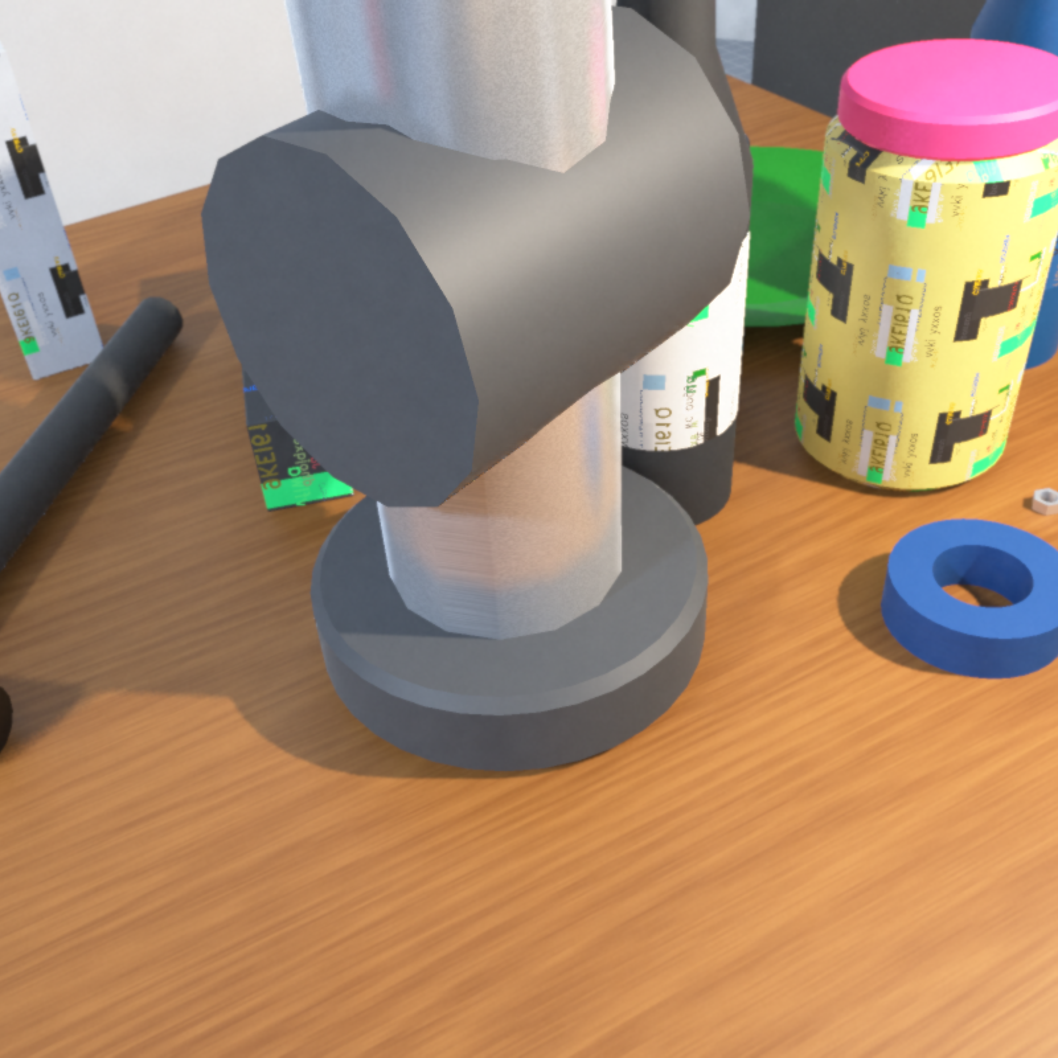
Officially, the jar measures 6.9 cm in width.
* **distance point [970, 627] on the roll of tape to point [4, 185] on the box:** 38.9 cm
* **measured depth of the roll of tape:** 33.3 cm
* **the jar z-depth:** 34.6 cm
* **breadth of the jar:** 6.9 cm
